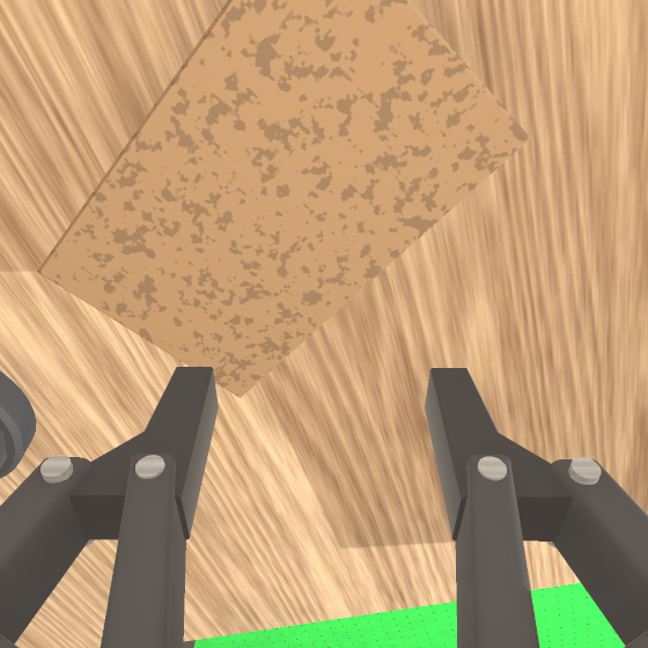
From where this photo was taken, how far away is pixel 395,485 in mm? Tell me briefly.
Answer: About 351 millimetres.
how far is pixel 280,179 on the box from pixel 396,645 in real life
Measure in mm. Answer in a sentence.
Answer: That's roughly 2367 millimetres.
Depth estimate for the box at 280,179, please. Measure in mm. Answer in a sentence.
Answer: It's about 145 millimetres away.
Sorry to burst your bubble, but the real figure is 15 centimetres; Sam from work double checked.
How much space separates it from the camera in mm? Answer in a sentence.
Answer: The camera is 150 millimetres from the box at 280,179.
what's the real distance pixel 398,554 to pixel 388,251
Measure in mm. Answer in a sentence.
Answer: It comes to 312 millimetres.
